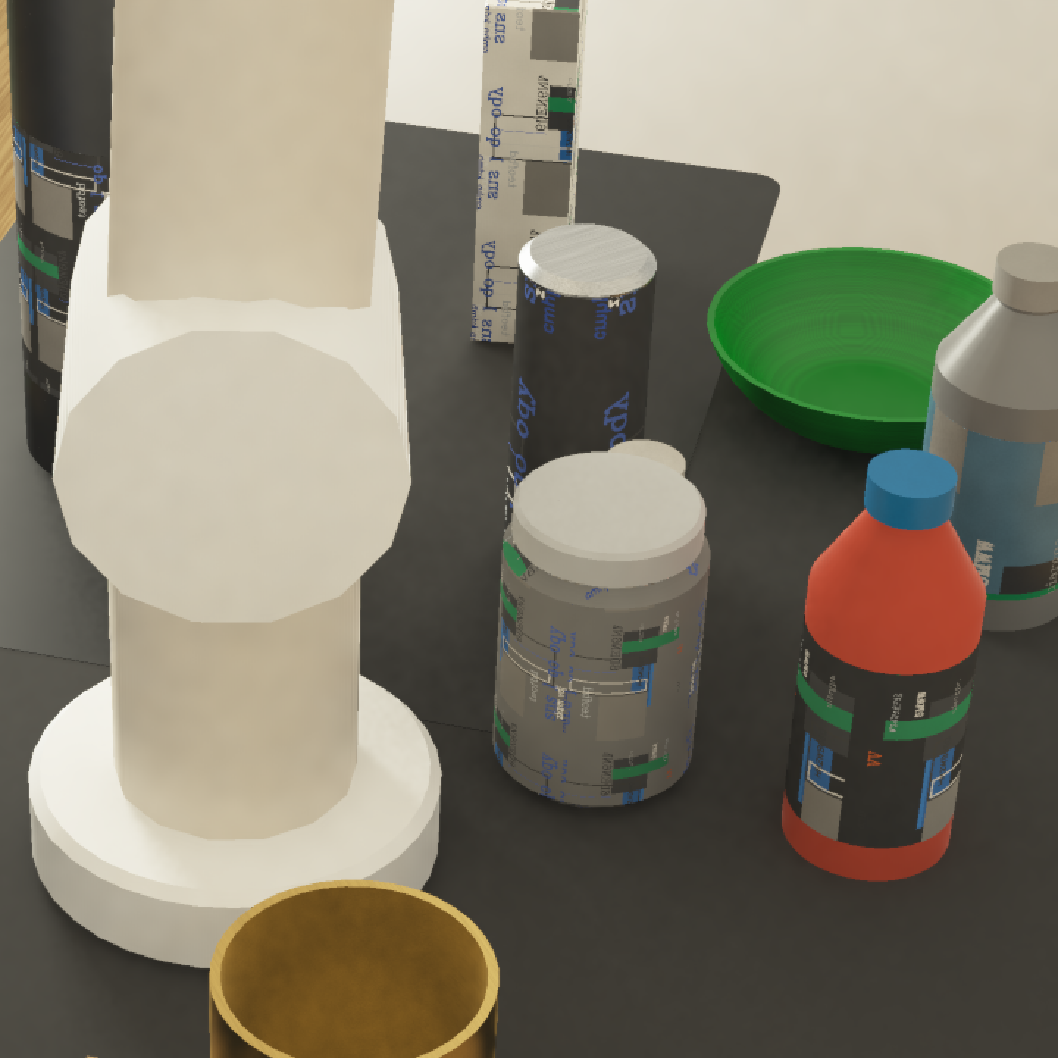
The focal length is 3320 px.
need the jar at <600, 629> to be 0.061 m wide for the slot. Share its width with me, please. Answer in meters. I'd put it at 0.072 m.
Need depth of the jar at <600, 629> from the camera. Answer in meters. Close to 1.149 m.
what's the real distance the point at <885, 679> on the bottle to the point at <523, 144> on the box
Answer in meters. Somewhere around 0.377 m.
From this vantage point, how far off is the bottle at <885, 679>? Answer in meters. It's about 1.125 m away.
